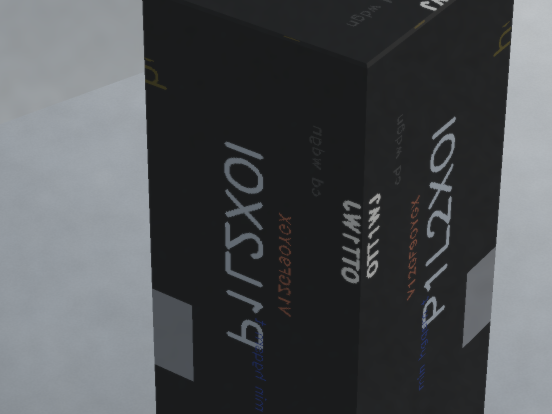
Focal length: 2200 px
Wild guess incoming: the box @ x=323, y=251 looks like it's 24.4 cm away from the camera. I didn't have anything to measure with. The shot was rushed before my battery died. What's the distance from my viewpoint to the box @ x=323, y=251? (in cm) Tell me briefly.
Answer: Looks like 56.8 cm.
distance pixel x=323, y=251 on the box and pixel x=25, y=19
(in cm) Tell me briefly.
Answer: It comes to 186.1 cm.
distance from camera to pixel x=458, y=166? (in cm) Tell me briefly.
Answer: 59.3 cm, roughly.
